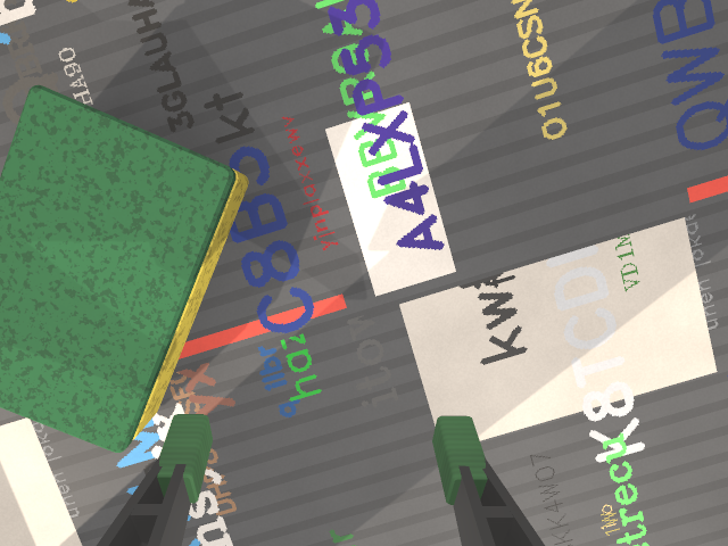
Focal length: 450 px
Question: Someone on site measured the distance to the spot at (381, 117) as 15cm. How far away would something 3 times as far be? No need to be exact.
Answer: 45cm

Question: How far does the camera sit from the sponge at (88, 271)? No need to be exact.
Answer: 12cm

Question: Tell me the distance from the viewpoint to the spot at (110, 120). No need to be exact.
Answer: 12cm

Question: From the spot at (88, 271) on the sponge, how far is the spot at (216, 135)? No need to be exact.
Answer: 6cm

